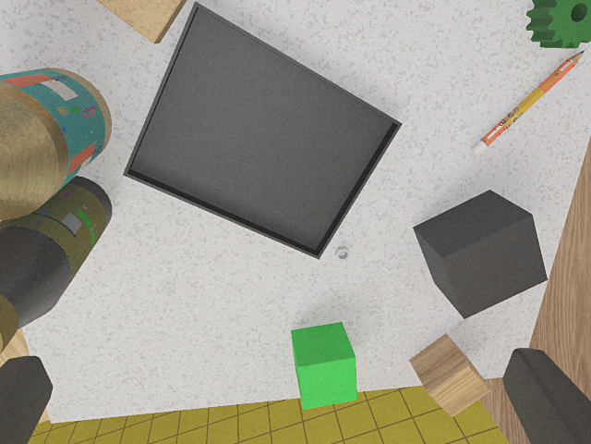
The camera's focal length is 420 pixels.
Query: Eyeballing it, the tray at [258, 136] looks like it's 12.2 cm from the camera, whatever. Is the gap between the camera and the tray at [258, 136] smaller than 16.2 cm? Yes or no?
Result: No.
